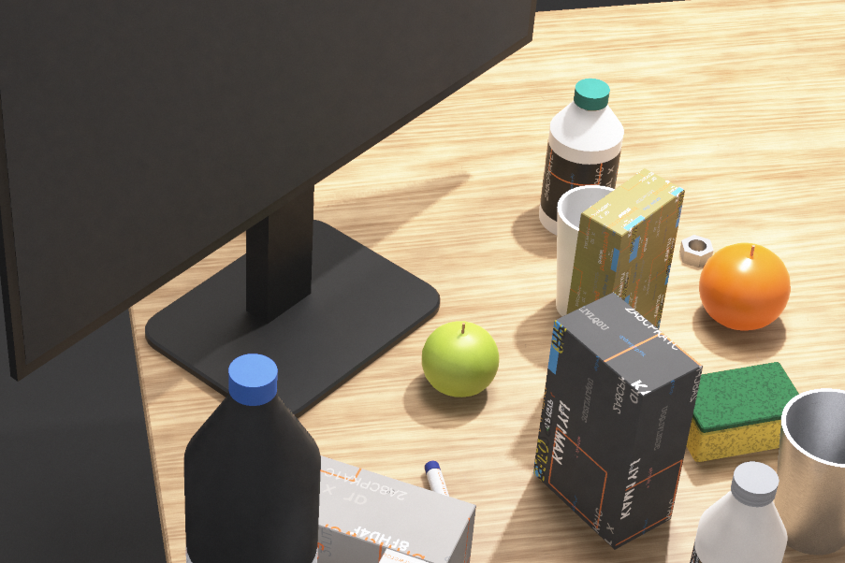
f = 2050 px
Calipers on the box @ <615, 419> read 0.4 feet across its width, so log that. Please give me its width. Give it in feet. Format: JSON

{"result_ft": 0.4}

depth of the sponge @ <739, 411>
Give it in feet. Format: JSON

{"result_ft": 5.8}

